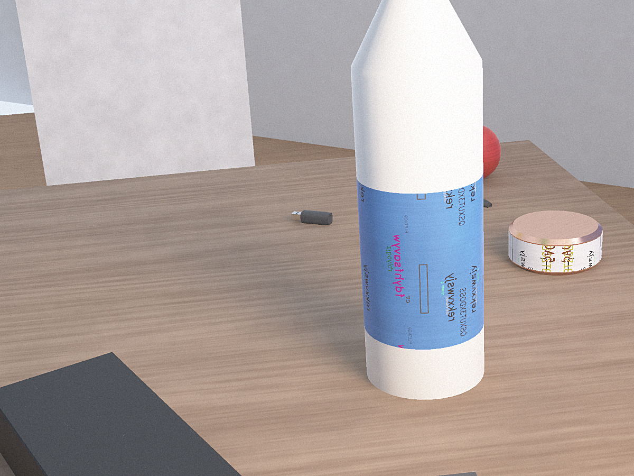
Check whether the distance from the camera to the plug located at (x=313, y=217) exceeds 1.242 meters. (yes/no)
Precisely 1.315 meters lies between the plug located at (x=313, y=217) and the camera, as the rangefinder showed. Yes
